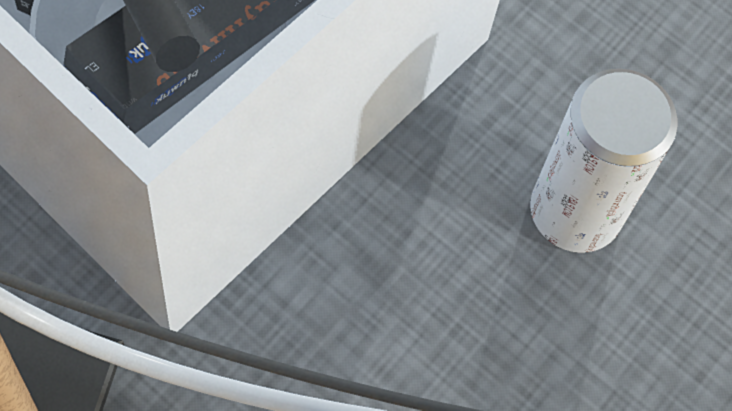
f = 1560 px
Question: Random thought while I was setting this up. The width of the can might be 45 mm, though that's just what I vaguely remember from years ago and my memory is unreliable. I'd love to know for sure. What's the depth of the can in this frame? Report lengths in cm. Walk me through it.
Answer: Real size ≈ 5.2 cm
Endpoints: (557, 134), (645, 187)
Size in the image = √((645 - 557)² + (187 - 134)²) = 103 px
Depth = focal length · real size / size in the image = 1560 · 5.2 / 103 = 78.8 cm
